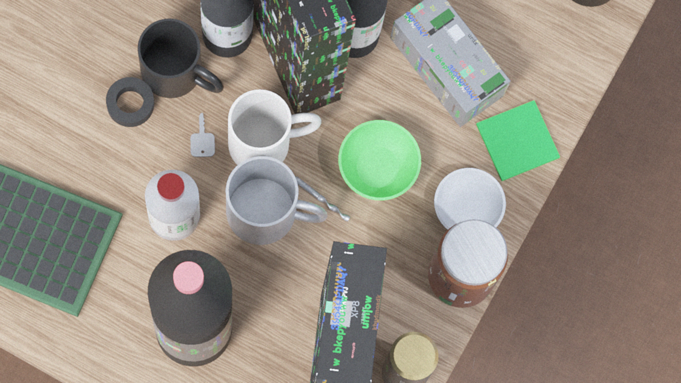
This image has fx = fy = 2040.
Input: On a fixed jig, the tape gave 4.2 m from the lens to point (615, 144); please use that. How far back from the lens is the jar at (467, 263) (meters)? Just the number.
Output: 3.01
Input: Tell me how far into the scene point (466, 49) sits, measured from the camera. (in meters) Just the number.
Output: 3.2
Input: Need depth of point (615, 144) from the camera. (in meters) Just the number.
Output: 4.2
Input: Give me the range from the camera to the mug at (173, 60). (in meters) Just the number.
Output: 3.26
